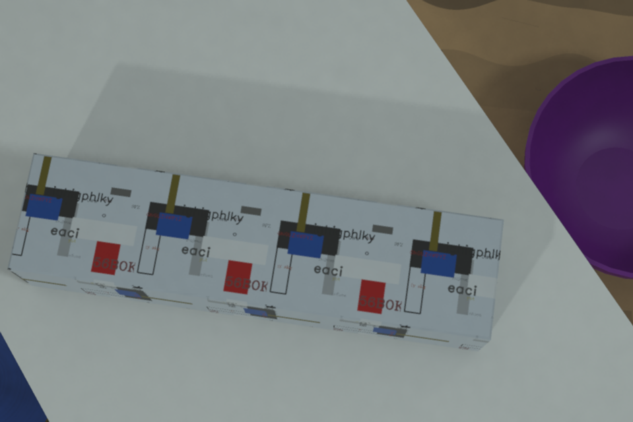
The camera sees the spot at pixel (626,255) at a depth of 737 millimetres.
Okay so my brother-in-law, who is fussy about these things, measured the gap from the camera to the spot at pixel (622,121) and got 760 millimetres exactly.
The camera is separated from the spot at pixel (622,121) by 760 millimetres.
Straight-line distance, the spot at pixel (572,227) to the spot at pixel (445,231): 354 millimetres.
